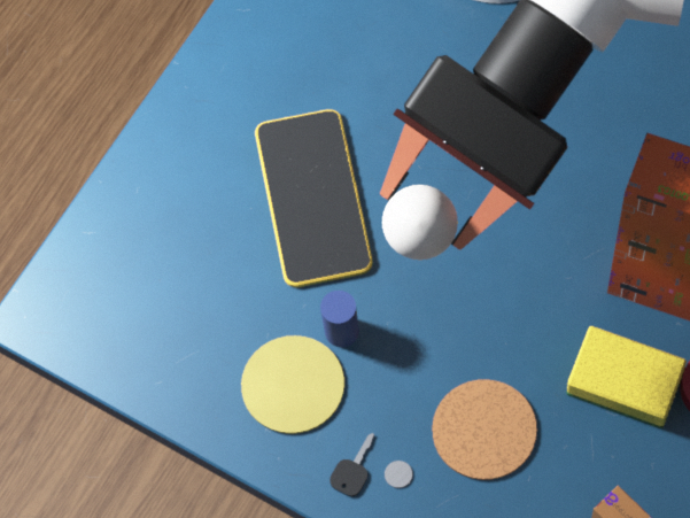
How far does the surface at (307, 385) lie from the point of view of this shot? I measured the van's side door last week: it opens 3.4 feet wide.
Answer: 5.6 feet.
